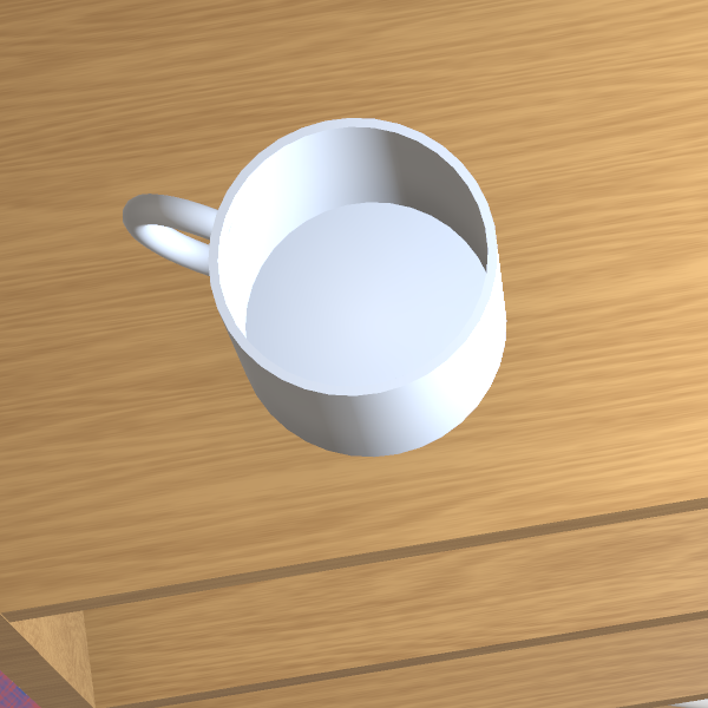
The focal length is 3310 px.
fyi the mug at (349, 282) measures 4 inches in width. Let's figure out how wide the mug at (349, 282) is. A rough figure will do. 4 inches.
